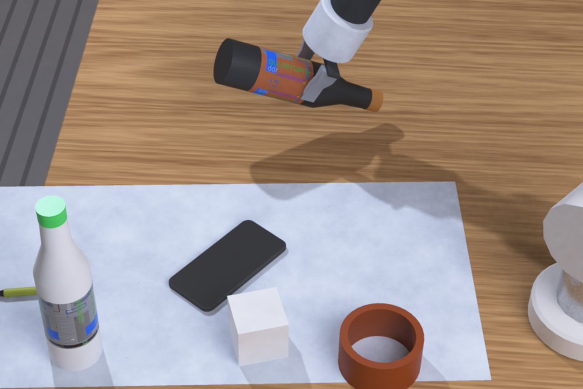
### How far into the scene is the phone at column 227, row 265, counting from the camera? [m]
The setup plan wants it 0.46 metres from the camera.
1.47 metres

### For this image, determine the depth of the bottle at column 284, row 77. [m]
1.56 metres

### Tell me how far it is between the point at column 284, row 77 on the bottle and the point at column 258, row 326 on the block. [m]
0.37 metres

